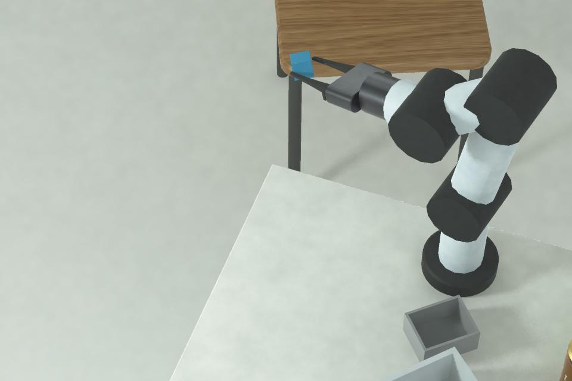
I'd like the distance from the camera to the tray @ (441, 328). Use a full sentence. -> Measured from the camera, the tray @ (441, 328) is 274 cm away.
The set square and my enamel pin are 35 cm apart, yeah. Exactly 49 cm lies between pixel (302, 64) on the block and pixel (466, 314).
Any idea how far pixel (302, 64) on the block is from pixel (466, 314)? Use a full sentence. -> A string stretched from pixel (302, 64) on the block to pixel (466, 314) would measure 49 cm.
